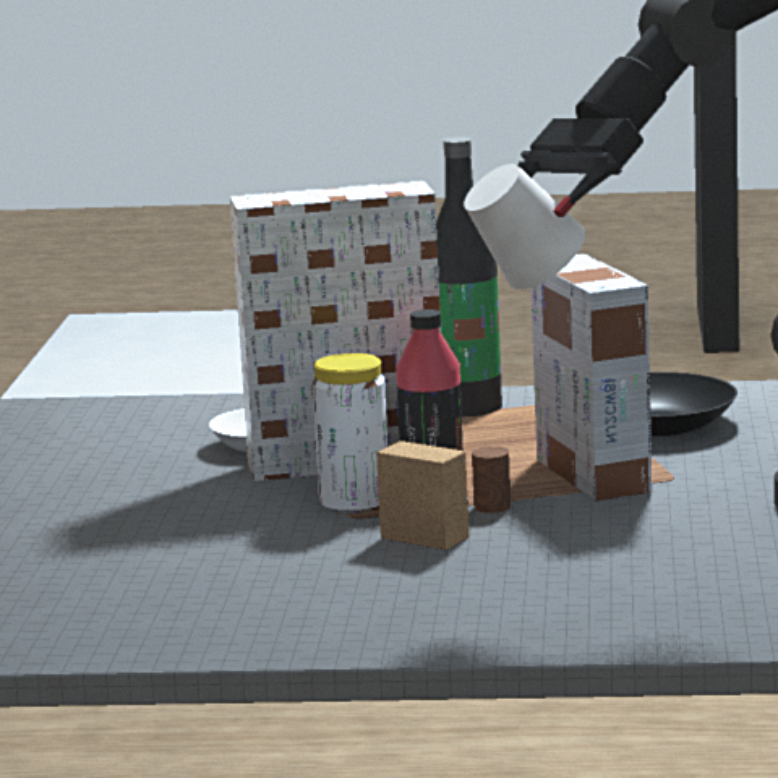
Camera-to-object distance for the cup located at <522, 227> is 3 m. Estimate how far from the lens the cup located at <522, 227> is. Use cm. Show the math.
Distance from the camera = 300.0 cm, as given
There's nothing to calculate: the depth is 300.0 cm.
